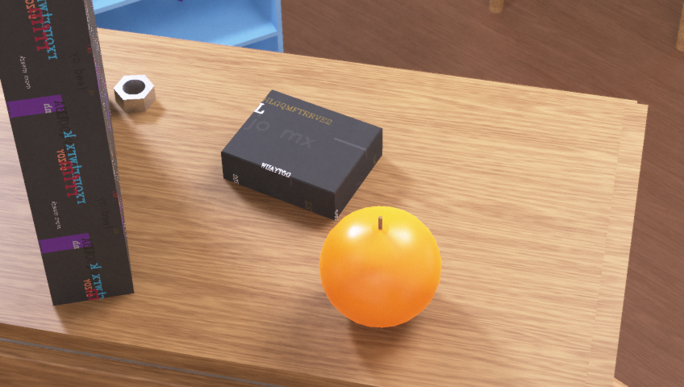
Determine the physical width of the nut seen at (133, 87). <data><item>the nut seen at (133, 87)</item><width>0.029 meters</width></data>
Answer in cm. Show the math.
Real size = 2.9 cm (given)
No estimate is needed, so the answer is 2.9 cm.
